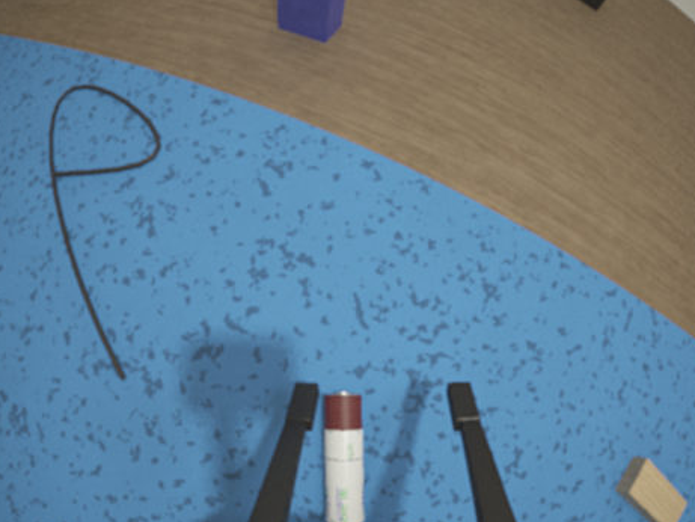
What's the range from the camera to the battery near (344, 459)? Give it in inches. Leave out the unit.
6.3
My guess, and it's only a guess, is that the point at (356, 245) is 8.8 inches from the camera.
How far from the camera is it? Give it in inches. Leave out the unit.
8.4
